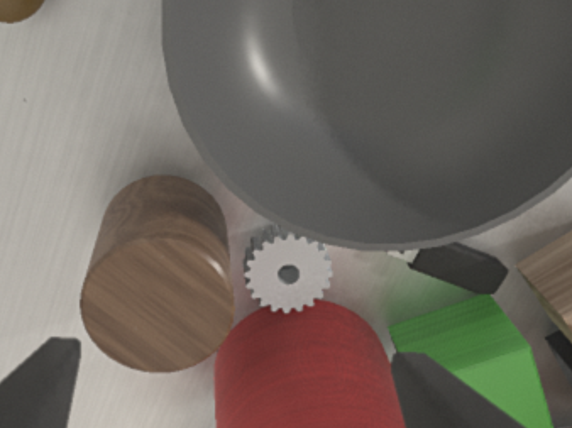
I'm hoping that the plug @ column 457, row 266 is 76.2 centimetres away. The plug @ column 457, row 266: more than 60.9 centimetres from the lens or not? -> nope
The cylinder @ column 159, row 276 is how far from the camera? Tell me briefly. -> Somewhere near 23.8 centimetres.
